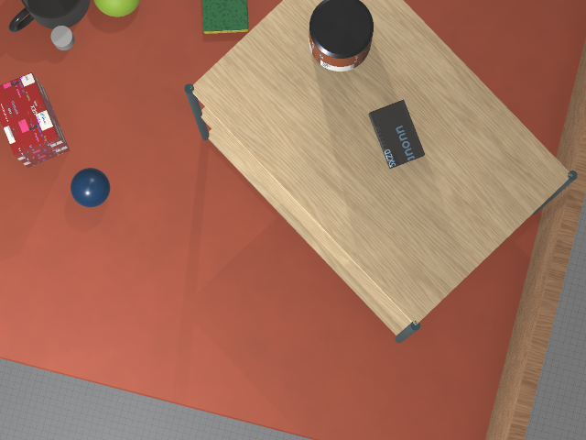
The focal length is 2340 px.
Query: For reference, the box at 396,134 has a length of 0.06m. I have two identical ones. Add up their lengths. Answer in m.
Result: 0.12m
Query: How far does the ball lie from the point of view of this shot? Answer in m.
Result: 2.77m
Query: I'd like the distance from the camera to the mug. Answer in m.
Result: 2.83m
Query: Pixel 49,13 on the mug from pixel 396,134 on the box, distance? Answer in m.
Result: 0.62m
